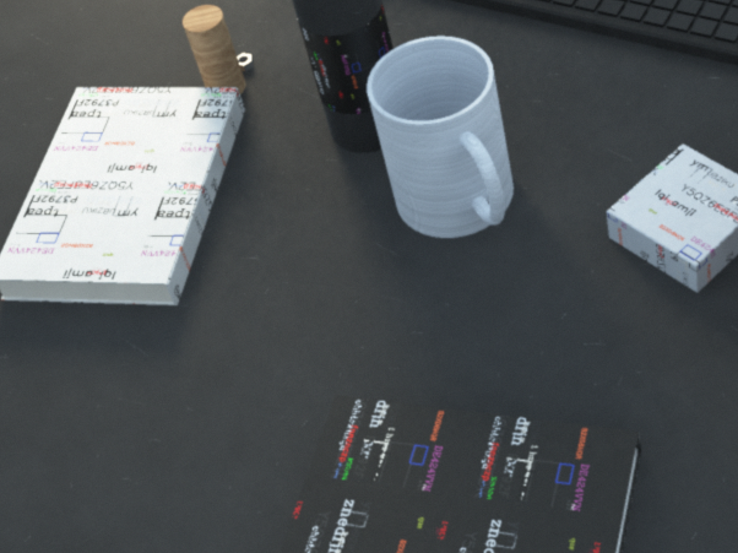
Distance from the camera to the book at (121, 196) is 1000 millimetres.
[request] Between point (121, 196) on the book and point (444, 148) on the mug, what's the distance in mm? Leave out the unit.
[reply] 234
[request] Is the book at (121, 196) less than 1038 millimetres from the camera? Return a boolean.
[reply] True
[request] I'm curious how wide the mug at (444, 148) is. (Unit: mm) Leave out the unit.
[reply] 74
